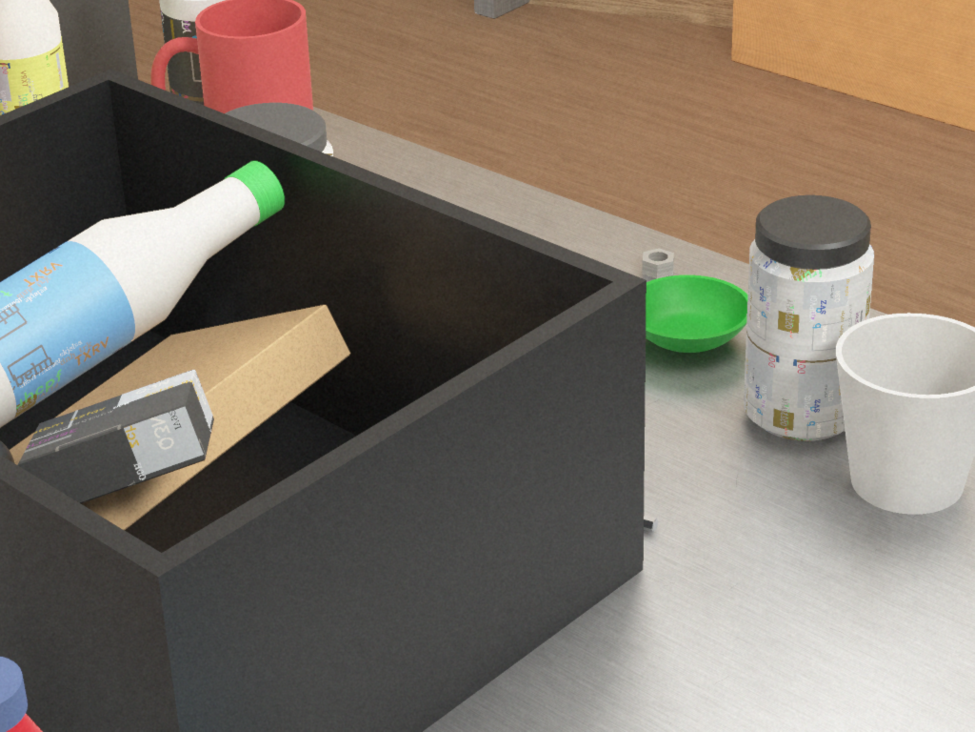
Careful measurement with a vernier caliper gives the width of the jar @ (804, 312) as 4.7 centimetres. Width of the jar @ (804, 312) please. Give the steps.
True span = 4.7 cm, as given
So the width is 4.7 cm.
